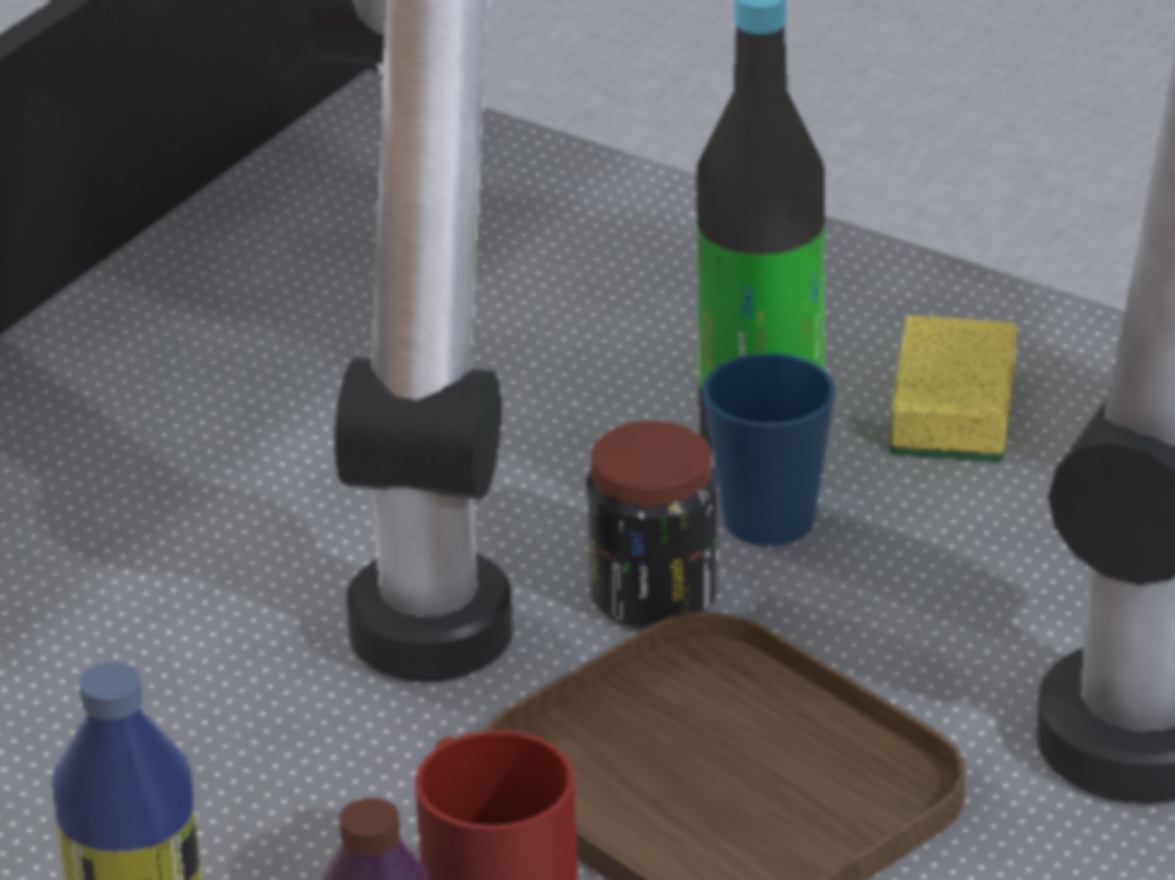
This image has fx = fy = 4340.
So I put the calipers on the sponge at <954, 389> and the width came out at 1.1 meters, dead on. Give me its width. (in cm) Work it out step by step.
1.1 meters can't be right, so I'll go by the picture.
Depth ≈ 265.2 cm
Edges: (895, 385), (1011, 392)
Span in pixels = √((1011 − 895)² + (392 − 385)²) = 116 px
Actual span = depth × span in pixels ÷ focal length = 265.2 × 116 ÷ 4340 = 7.1 cm
